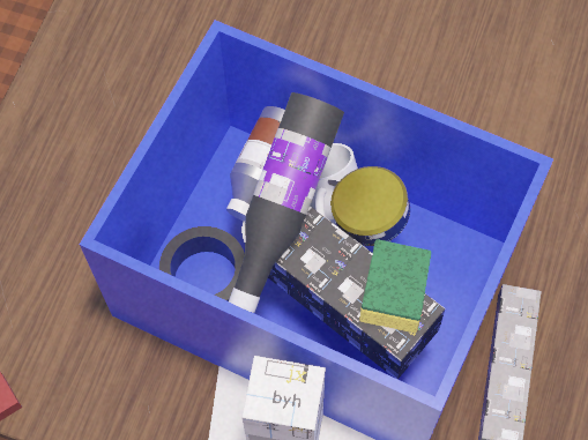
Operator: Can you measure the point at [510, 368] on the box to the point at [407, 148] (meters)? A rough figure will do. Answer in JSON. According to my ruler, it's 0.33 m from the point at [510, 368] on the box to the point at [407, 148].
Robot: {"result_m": 0.33}
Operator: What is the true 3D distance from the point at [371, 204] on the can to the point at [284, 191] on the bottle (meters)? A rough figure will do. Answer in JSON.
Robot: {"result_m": 0.14}
